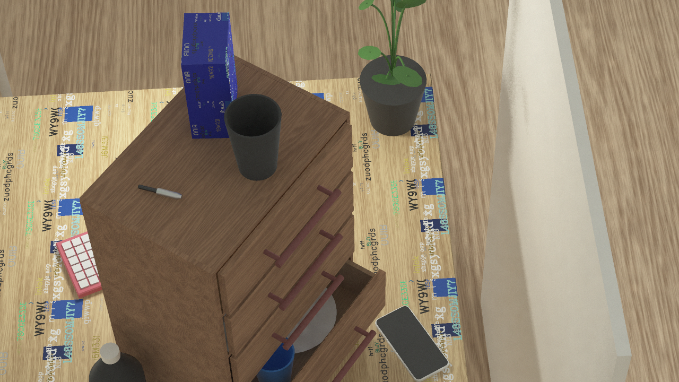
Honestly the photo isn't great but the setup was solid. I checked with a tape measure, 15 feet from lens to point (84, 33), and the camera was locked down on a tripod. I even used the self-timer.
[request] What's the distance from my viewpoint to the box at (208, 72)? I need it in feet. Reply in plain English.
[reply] It's 7.4 feet away.
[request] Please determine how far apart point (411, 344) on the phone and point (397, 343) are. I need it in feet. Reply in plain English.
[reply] Straight line: 0.1 feet.
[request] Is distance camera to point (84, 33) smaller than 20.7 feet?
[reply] yes
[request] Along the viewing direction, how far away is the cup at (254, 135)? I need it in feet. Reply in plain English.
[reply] The camera is 7.7 feet from the cup at (254, 135).
